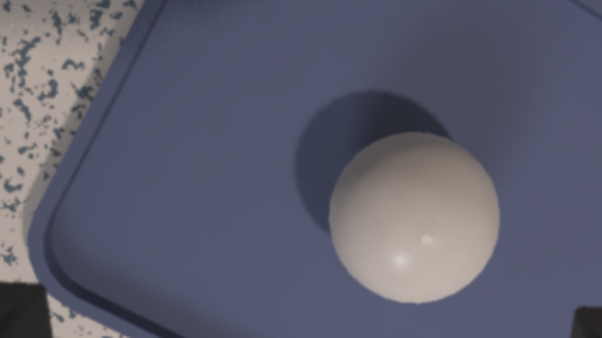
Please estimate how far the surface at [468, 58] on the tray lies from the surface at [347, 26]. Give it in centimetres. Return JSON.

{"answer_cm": 4.5}

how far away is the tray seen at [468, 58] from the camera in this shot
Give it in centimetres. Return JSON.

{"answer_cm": 29.3}

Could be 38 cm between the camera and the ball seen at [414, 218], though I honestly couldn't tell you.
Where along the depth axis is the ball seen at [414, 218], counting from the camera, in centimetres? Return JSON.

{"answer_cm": 24.7}

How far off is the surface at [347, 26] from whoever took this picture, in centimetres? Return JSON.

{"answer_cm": 29.2}

